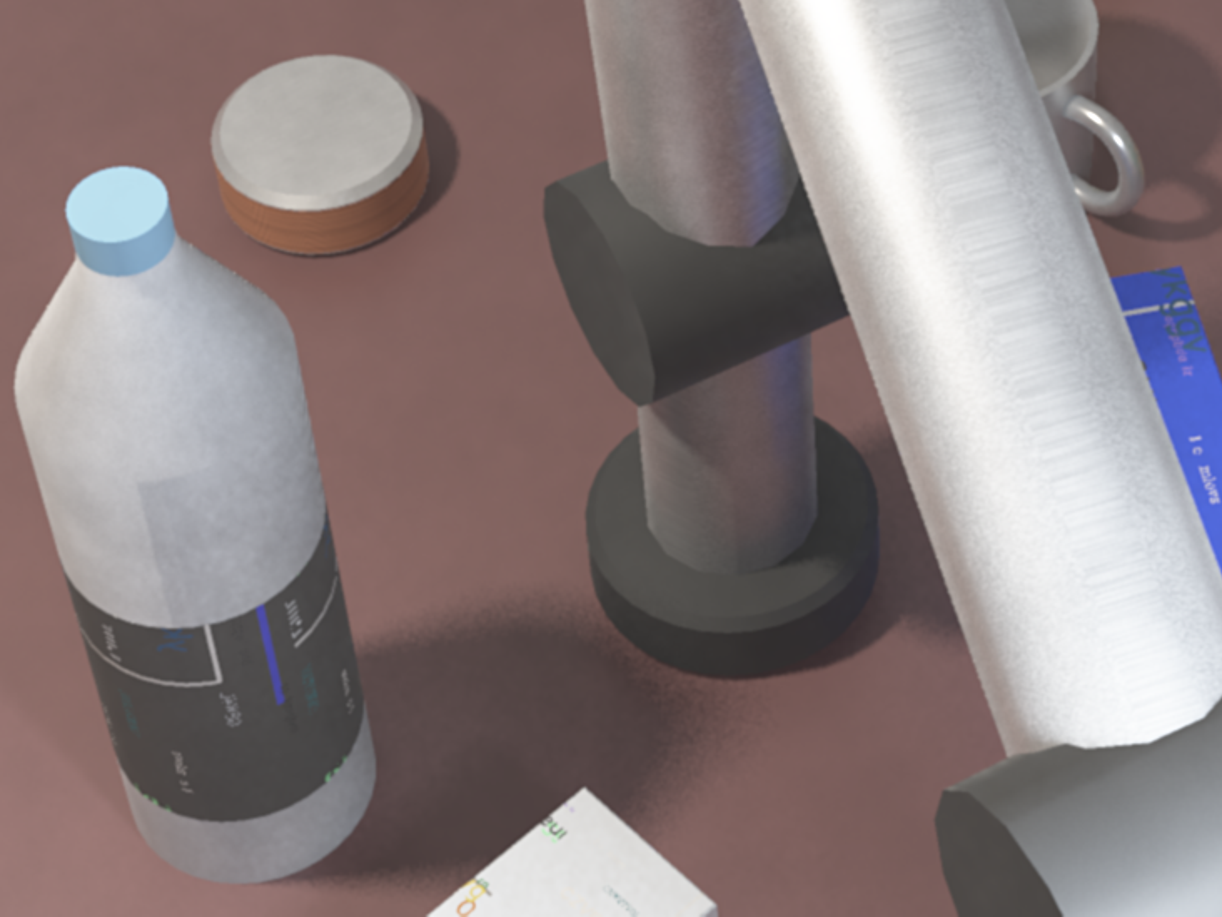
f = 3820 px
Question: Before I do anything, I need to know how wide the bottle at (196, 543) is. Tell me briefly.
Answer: Around 3.4 in, I'd say.

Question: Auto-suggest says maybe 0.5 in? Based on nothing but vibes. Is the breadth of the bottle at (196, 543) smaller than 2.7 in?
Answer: No.

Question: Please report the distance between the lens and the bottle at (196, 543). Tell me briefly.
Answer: About 47.2 in.

